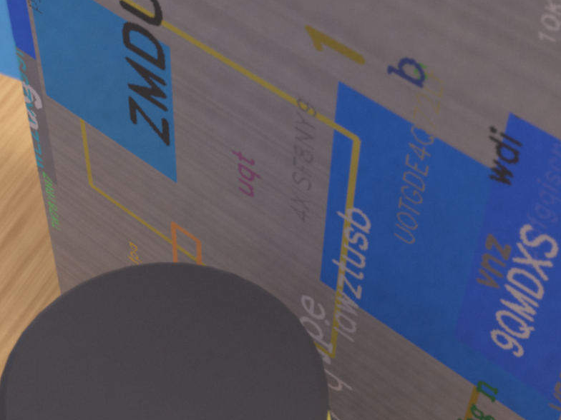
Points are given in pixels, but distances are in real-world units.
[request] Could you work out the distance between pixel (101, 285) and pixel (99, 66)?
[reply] 65 mm
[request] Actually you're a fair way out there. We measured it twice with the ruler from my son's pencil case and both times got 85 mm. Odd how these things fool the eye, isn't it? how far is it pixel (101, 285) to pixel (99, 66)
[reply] 85 mm
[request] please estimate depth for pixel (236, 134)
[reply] 329 mm
